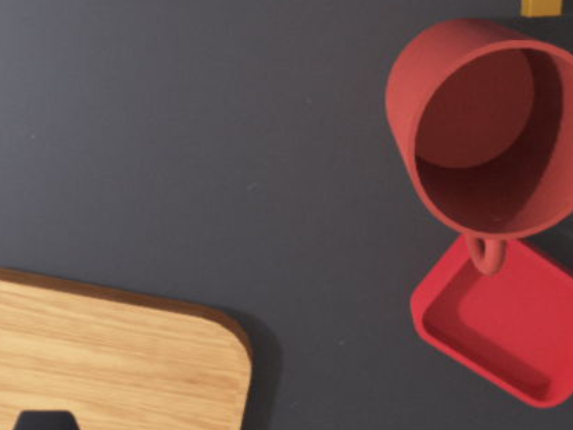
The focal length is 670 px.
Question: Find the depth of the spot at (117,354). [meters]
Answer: 0.461m

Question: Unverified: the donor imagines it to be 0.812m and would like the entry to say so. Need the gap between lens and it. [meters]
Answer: 0.461m

